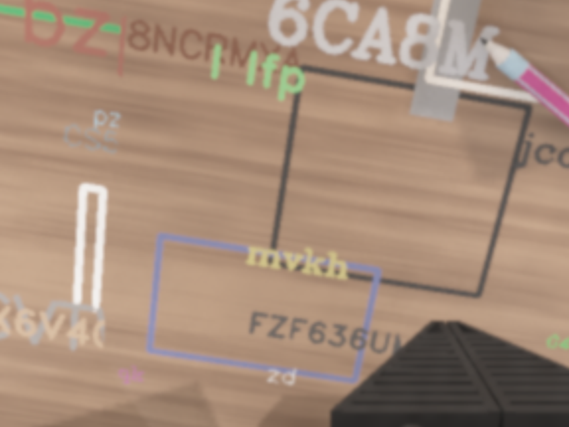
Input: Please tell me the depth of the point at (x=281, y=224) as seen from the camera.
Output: Around 20.4 cm
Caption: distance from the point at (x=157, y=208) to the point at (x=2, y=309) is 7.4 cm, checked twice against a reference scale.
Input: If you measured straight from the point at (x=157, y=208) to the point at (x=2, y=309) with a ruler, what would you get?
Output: 7.4 cm
